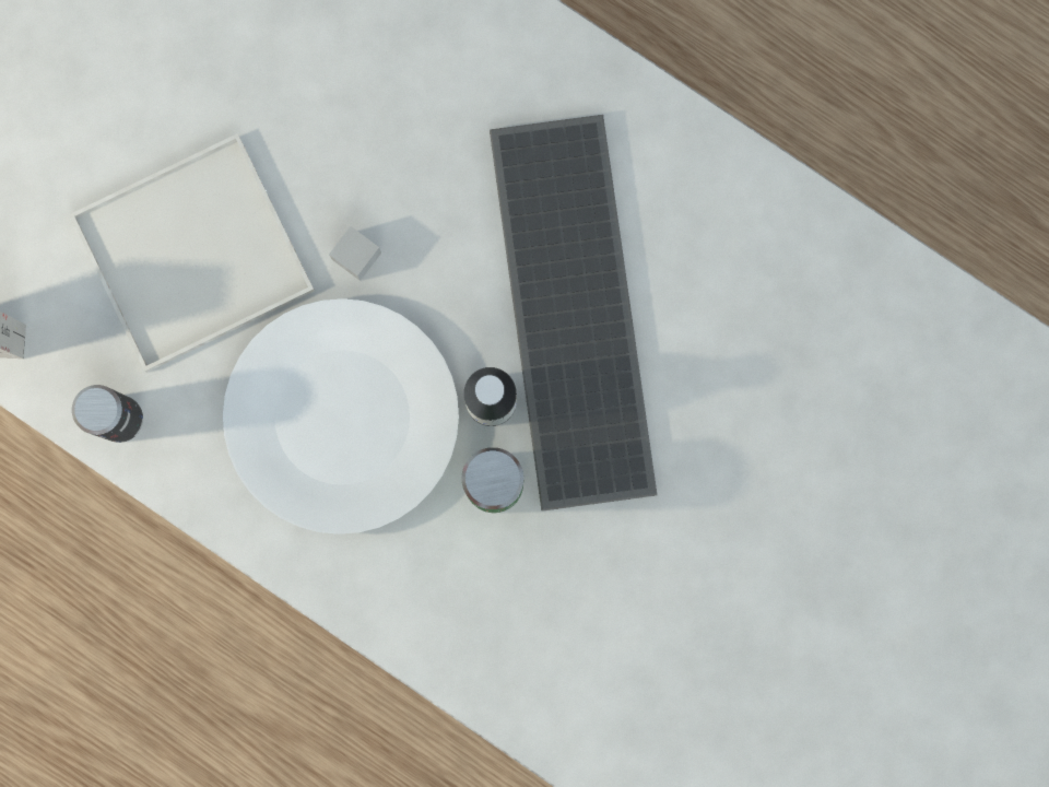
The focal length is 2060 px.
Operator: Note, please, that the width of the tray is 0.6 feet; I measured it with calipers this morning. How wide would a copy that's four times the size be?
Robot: 2.4 feet
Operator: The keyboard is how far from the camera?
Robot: Around 6.6 feet
